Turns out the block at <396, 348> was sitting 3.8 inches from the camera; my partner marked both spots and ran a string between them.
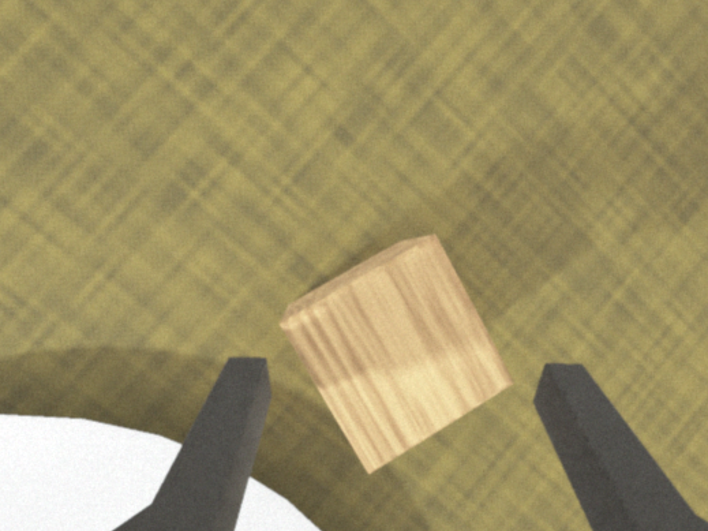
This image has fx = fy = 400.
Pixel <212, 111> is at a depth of 5.2 inches.
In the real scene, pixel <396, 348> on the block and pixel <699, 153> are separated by 5.8 inches, point to point.
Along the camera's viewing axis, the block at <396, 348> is 3.8 inches out.
